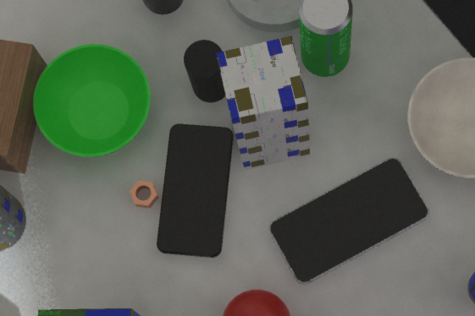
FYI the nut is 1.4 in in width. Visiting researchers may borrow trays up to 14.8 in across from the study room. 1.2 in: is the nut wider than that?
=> Yes.
